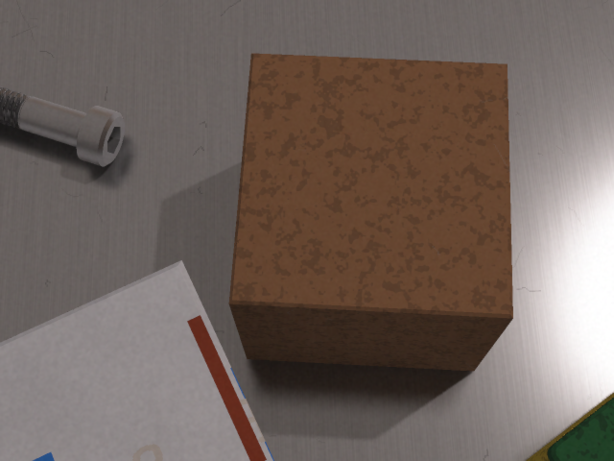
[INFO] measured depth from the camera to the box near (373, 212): 23.6 centimetres
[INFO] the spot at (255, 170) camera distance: 24 centimetres
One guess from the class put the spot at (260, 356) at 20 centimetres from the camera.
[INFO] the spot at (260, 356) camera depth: 28.1 centimetres
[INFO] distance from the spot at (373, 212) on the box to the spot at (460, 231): 2.2 centimetres
